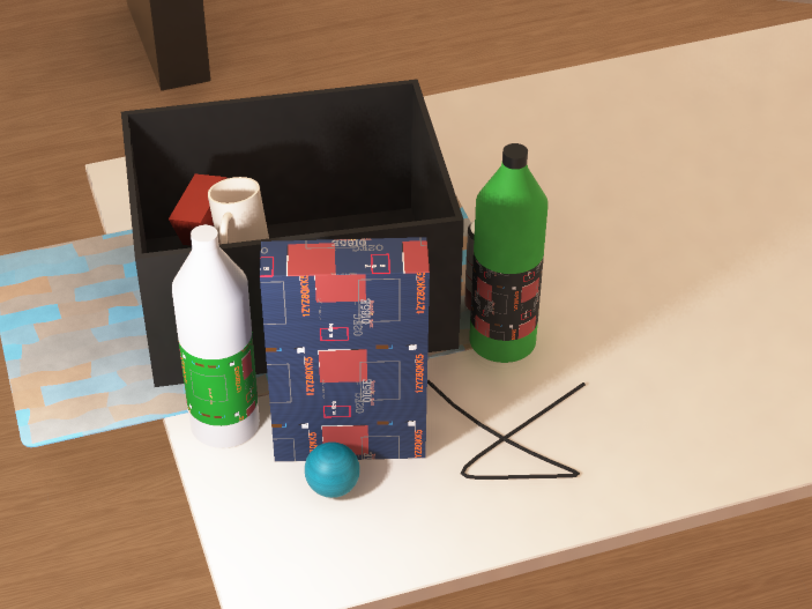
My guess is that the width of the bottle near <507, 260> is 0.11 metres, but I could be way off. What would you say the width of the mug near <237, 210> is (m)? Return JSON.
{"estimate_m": 0.07}
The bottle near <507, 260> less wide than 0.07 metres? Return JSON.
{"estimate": false}
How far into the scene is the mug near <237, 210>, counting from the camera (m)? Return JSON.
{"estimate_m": 1.98}
